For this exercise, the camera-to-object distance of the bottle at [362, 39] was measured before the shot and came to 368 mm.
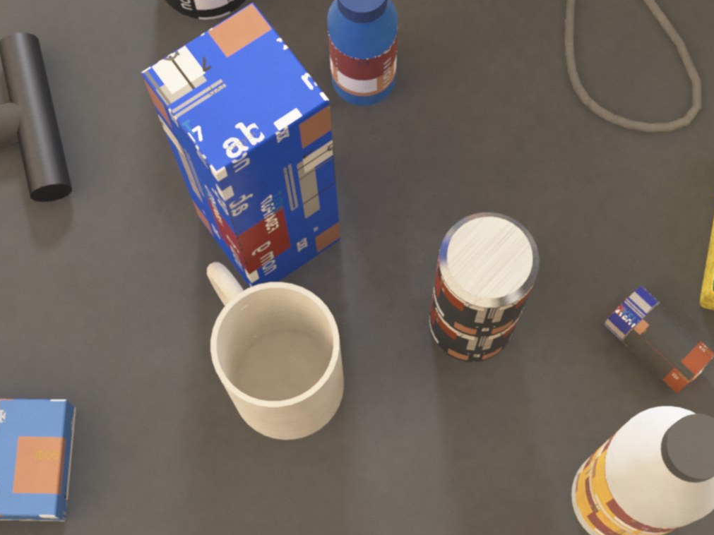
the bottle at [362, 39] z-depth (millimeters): 368
